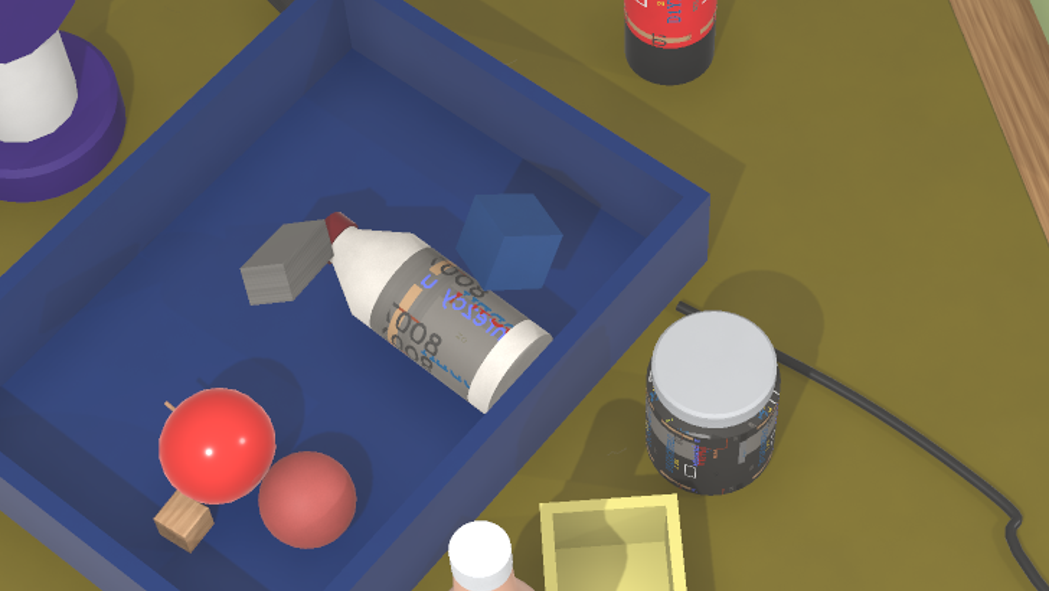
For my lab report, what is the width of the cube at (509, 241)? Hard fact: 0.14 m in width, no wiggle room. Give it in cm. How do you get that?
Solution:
Physical size ≈ 14.0 cm (given)
So the width is 14.0 cm.
